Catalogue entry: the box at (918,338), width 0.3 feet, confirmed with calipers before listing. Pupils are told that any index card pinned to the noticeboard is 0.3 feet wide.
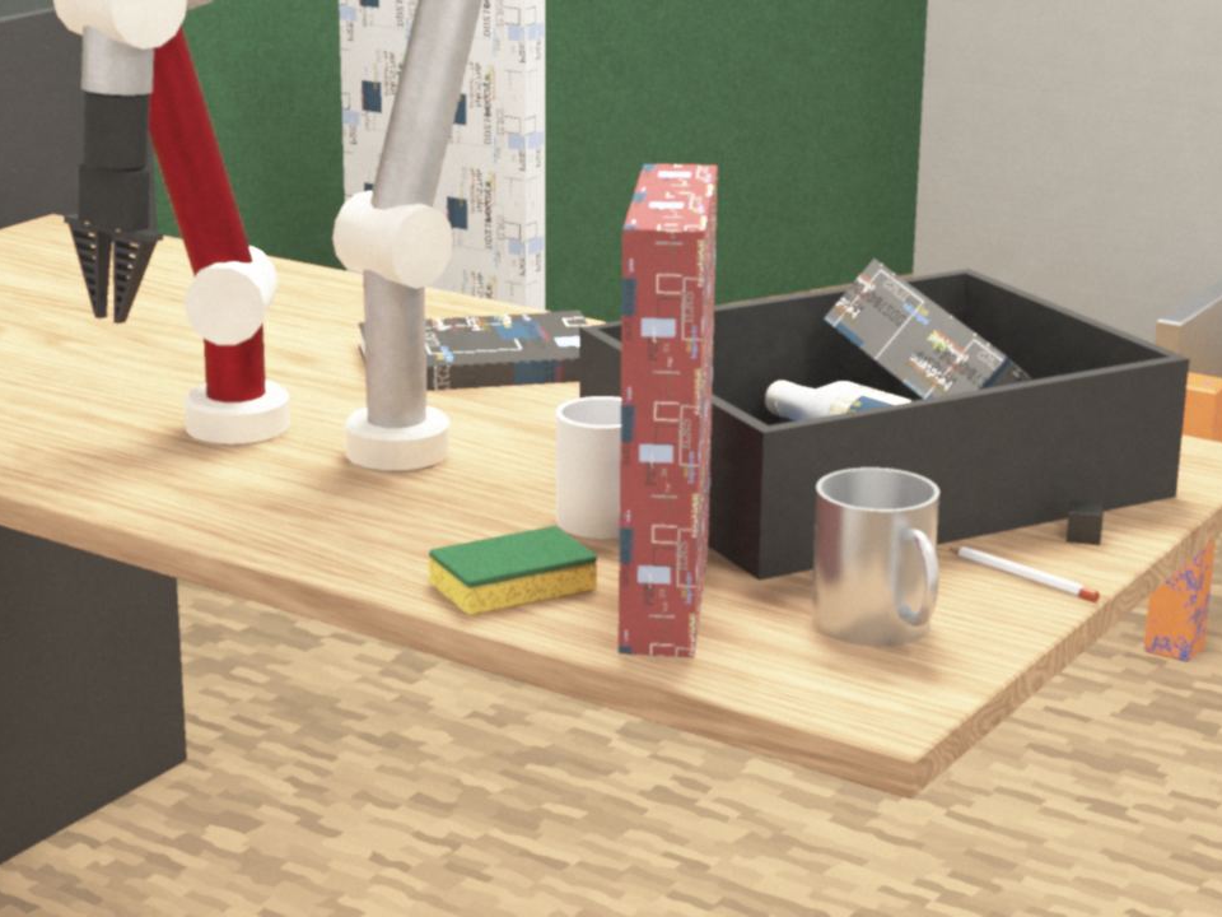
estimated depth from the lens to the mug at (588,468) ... 8.6 feet.
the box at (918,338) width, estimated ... 0.3 feet.
